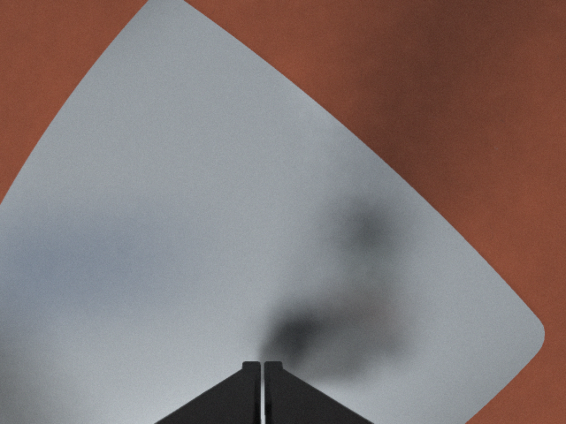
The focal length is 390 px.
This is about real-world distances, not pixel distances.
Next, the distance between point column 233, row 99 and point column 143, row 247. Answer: approx. 3.1 inches
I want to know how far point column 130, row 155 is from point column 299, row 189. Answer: approx. 3.3 inches
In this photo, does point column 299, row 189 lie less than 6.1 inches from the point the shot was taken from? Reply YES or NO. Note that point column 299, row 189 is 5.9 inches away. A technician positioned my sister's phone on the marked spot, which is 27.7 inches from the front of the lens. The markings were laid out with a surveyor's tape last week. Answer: YES
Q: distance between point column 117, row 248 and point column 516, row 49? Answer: approx. 7.7 inches
